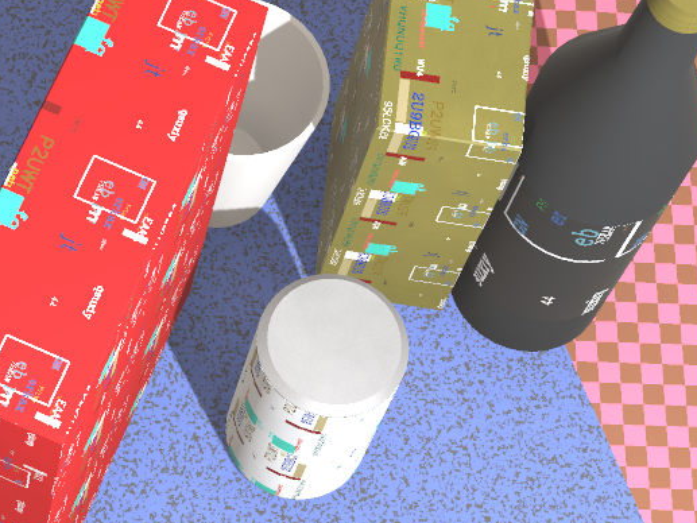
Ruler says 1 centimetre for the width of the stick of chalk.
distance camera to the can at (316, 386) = 117.4 centimetres
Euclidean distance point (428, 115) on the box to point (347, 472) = 18.9 centimetres
